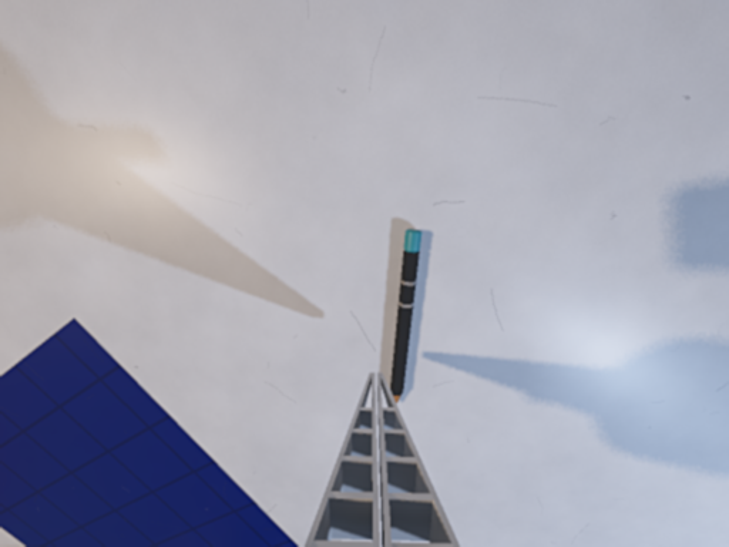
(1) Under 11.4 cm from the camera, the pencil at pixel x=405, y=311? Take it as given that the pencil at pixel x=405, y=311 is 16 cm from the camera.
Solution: no
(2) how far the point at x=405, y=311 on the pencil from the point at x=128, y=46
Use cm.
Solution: about 20.9 cm
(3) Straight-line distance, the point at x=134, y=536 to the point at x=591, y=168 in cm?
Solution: about 49 cm
